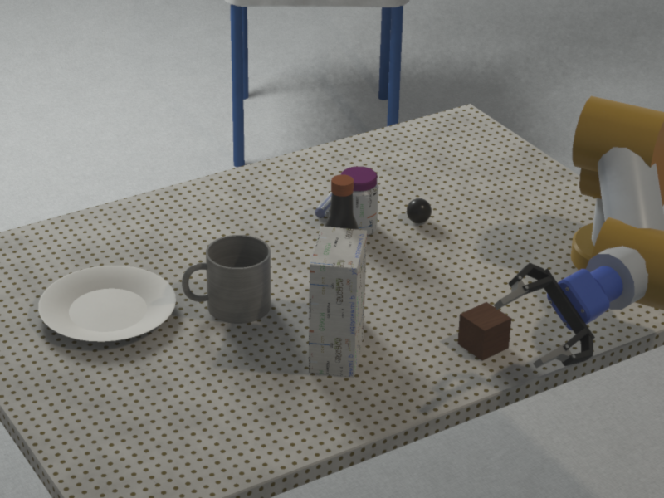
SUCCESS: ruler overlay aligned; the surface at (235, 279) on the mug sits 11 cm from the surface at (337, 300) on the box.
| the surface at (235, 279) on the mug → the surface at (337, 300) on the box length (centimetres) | 11 |
